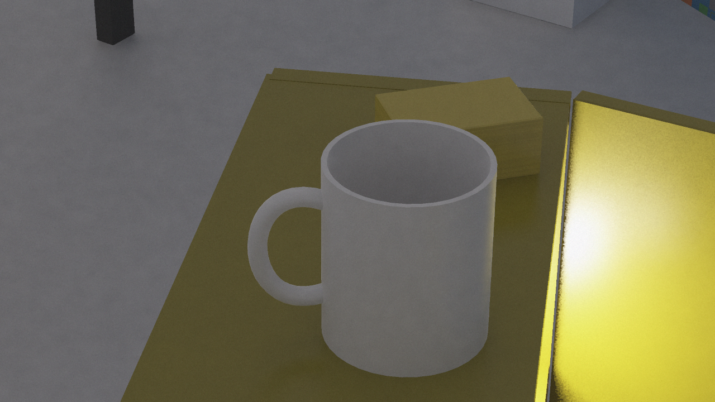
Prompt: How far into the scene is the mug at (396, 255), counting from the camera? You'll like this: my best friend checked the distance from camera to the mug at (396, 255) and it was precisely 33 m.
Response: I think there's been a mix-up: it looks like 32.9 in, not 33 m.

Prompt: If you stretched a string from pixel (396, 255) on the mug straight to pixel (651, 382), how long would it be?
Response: About 16.5 in apart.

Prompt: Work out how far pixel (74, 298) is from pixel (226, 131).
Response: Approximately 26.8 in.

